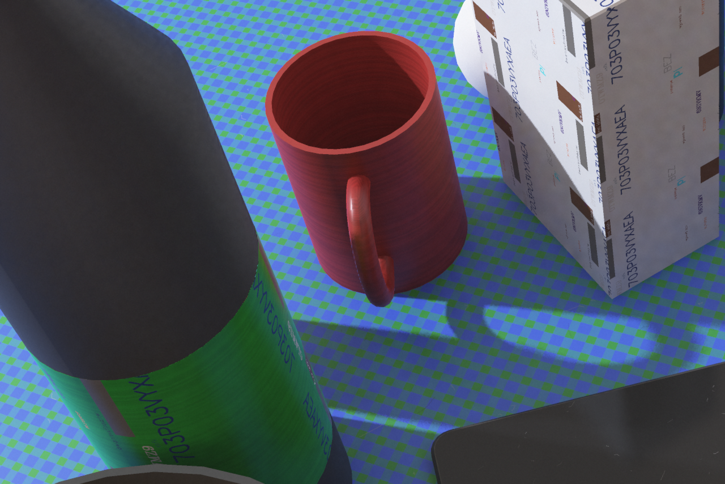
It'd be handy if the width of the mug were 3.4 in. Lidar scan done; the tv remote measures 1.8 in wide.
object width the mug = 2.9 in.
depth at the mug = 22.4 in.
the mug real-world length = 4.8 in.
